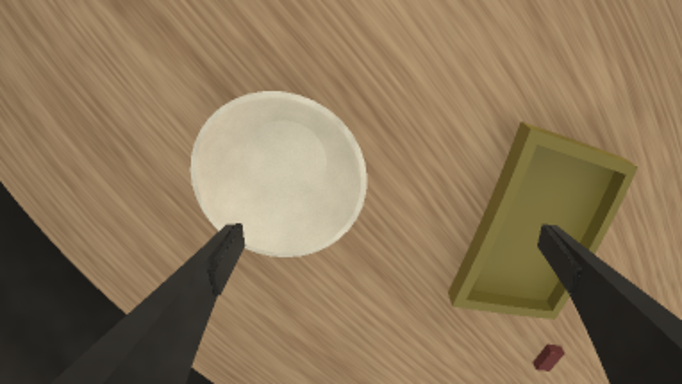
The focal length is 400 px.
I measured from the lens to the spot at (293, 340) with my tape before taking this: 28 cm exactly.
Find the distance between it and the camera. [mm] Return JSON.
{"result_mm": 280}

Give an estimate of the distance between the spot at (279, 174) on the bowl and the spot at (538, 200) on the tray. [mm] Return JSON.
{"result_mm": 153}

